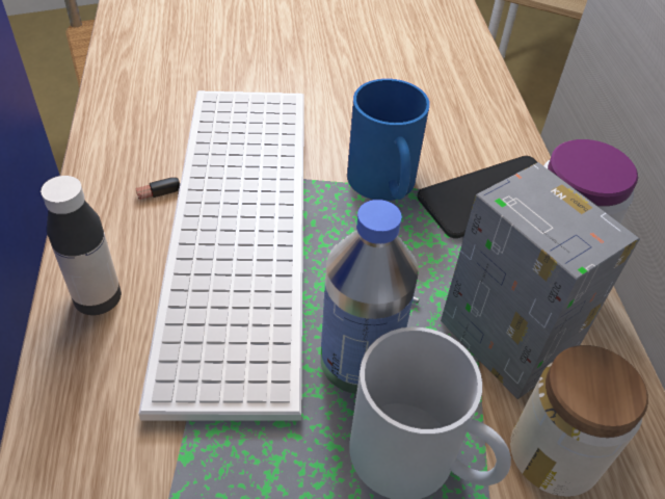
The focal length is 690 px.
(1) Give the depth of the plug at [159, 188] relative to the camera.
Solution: 72.5 centimeters
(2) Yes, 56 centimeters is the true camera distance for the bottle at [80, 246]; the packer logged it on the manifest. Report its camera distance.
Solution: 56 centimeters
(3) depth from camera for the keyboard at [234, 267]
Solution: 65.1 centimeters
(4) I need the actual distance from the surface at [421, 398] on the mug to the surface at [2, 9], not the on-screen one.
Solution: 98.6 centimeters
